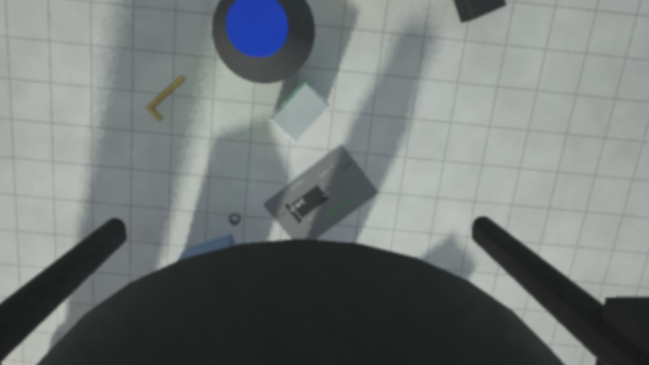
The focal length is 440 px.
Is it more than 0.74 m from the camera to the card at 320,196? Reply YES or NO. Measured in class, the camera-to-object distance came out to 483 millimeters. NO
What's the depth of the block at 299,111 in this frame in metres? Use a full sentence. Along the camera's viewing axis, the block at 299,111 is 0.408 m out.
